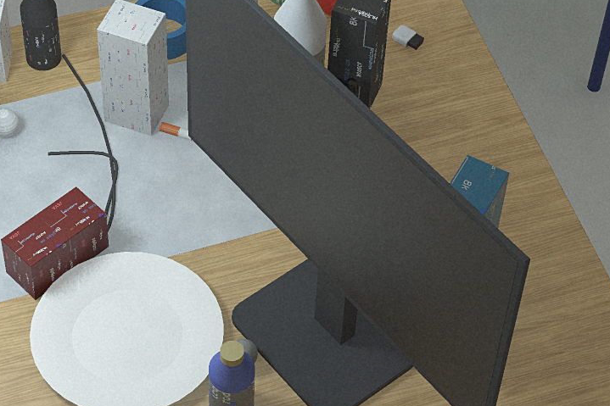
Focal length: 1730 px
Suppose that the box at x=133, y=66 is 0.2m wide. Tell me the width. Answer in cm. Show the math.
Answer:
True size = 20.0 cm (given)
So the width is 20.0 cm.
